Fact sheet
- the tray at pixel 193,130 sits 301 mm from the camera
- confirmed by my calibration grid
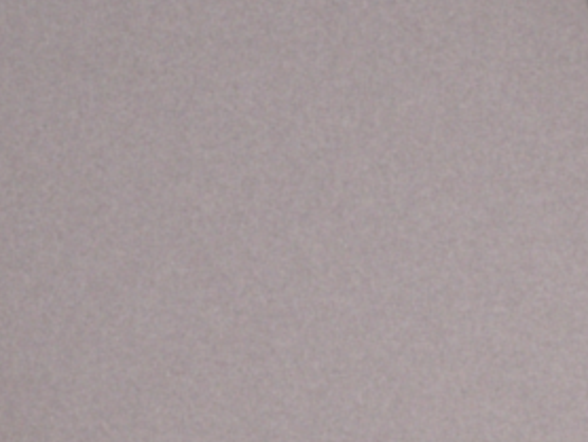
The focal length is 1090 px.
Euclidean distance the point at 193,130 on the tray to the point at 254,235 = 36 mm
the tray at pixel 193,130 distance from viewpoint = 301 mm
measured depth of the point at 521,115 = 305 mm
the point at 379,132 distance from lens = 304 mm
